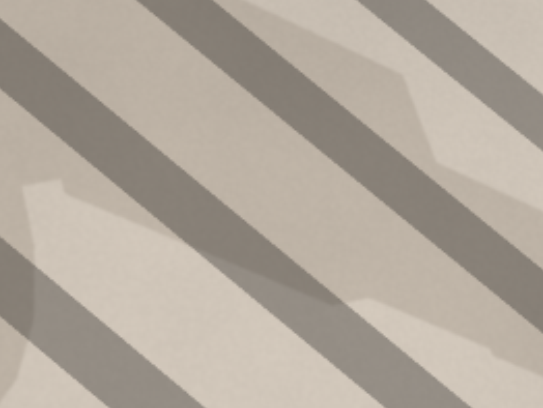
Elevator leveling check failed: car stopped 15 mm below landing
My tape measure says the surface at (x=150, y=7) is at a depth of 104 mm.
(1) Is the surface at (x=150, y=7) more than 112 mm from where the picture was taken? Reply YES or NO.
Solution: NO
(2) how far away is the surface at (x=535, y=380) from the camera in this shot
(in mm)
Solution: The camera is 97 mm from the surface at (x=535, y=380).
